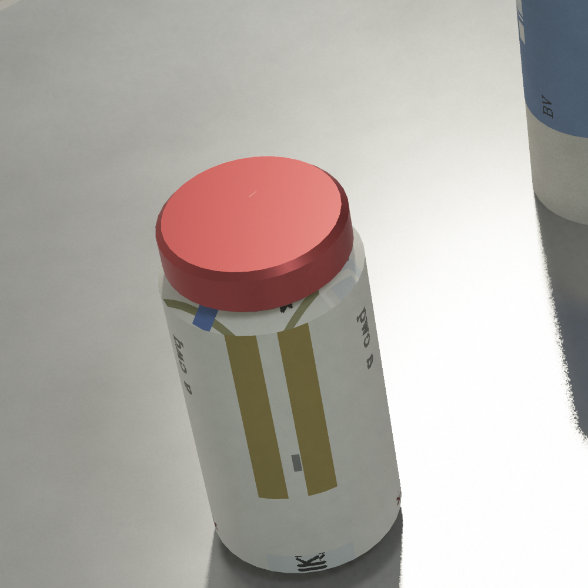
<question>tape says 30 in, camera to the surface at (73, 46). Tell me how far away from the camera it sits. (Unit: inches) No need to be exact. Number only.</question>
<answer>30</answer>
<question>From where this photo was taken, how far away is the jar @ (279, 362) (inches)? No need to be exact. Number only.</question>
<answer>20</answer>
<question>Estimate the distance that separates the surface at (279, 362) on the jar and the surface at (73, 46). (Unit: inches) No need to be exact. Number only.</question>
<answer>11</answer>
